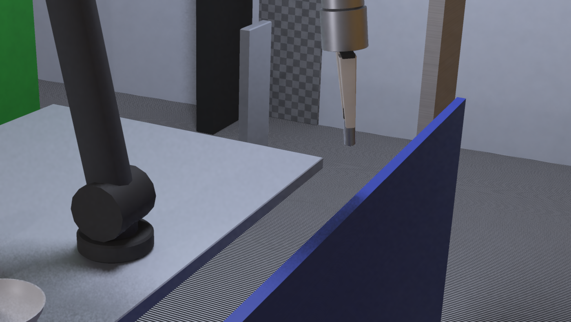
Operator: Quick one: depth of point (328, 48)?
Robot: 1.32 meters
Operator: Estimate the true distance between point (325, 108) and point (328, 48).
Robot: 3.19 meters
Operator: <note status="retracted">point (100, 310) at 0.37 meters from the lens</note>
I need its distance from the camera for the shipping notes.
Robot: 1.42 meters
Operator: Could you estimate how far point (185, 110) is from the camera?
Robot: 4.69 meters
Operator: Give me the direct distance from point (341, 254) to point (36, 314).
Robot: 0.46 meters
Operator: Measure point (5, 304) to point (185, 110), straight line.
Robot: 3.33 meters
